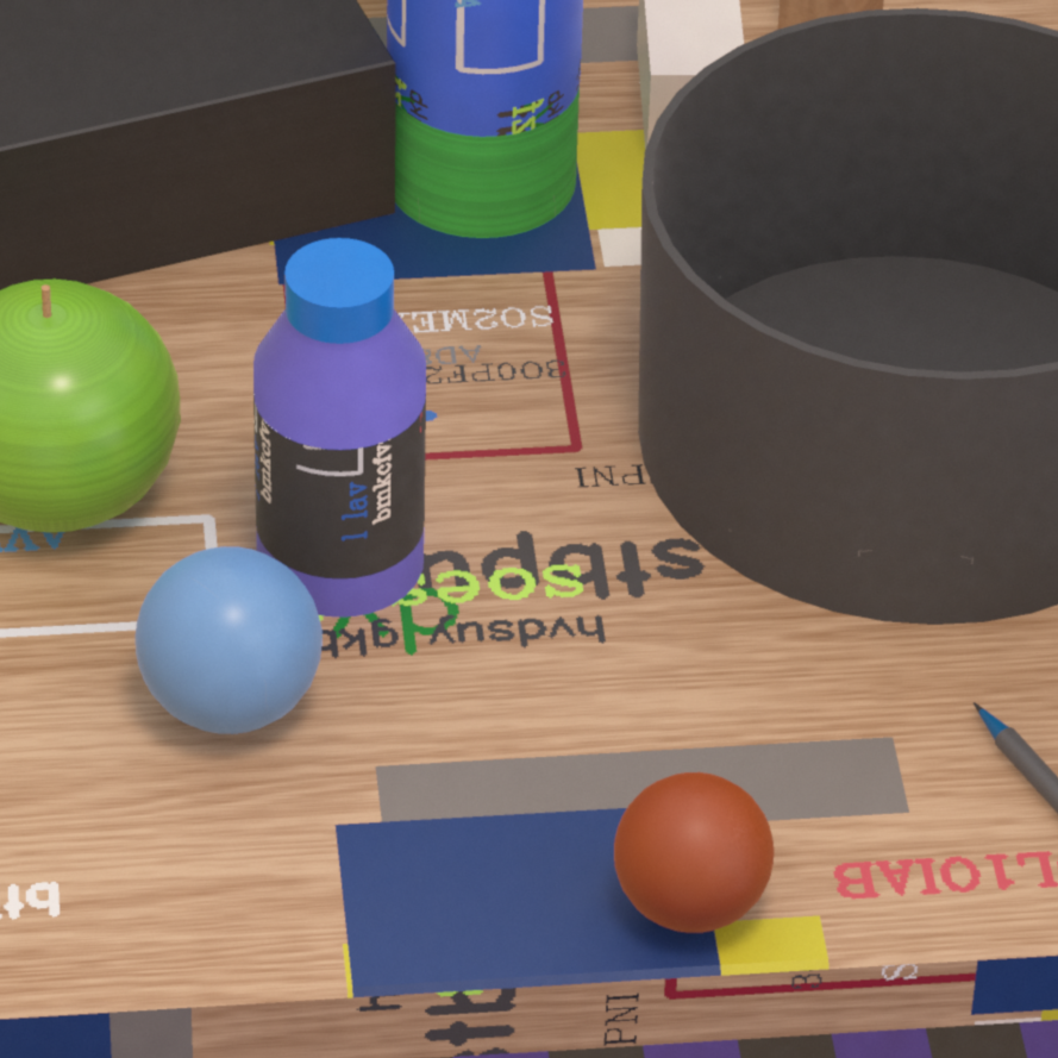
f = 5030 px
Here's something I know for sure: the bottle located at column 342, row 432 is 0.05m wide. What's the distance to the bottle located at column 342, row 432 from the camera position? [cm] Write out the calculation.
True size = 5.0 cm (from the question)
Endpoints: (254, 427), (425, 427)
Size in the image = 425 - 254 = 171 px
Depth = focal length × true size / size in the image = 5030 × 5.0 / 171 = 147.1 cm
